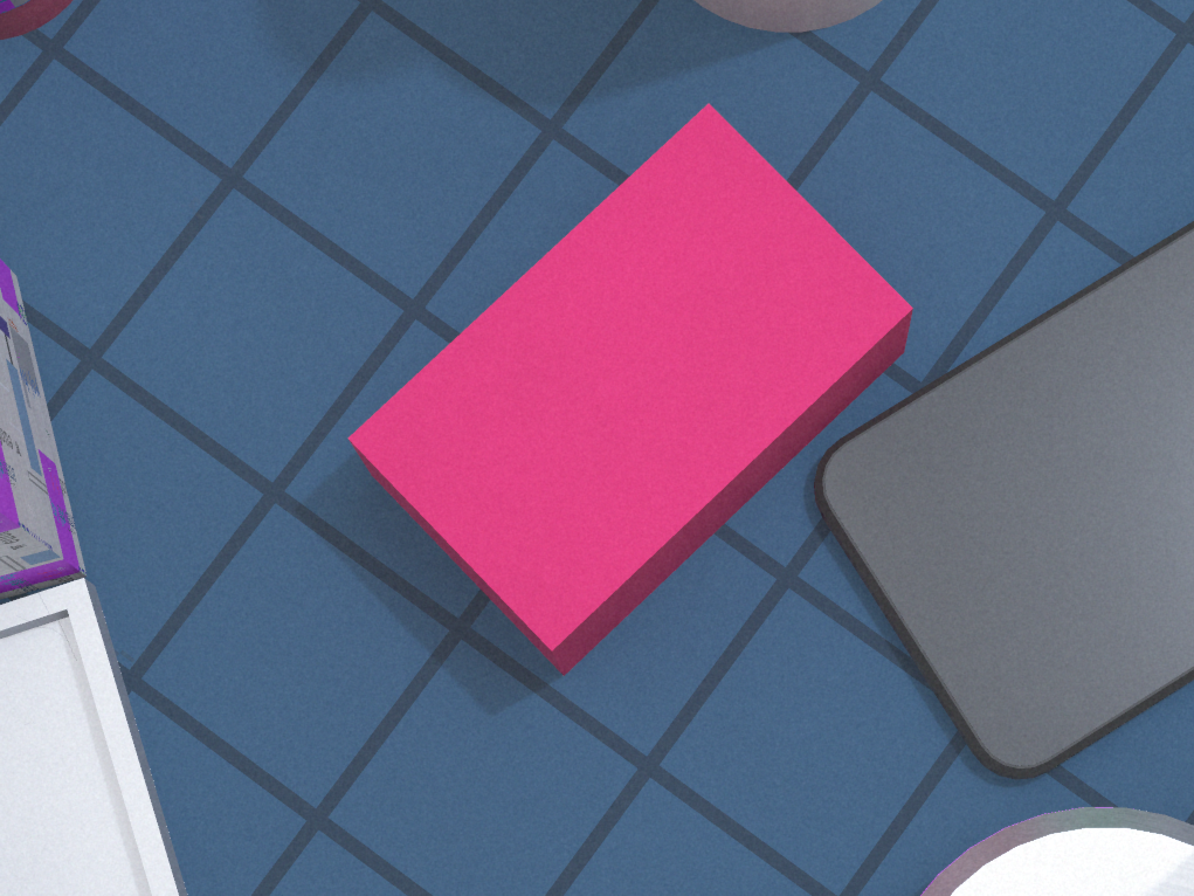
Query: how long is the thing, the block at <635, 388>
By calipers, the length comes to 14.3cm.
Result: 14.3cm
